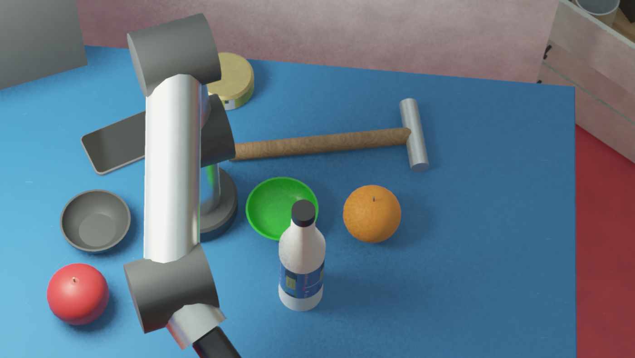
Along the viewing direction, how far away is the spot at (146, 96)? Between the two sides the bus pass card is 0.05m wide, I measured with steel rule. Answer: 1.77m.
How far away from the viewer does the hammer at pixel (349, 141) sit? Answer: 2.05m.
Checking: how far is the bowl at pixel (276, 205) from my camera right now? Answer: 2.02m.
